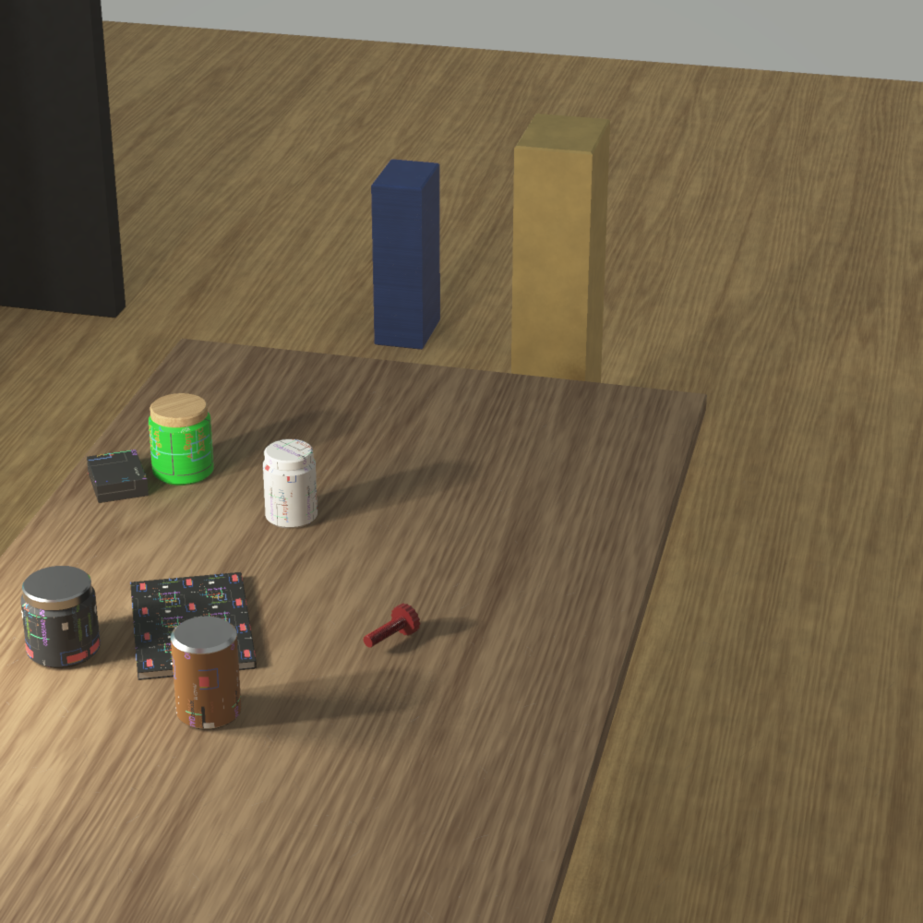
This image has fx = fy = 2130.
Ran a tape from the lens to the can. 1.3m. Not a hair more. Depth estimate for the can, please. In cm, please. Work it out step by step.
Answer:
Distance = 130.0 cm (as stated)
Answer: 130.0 cm
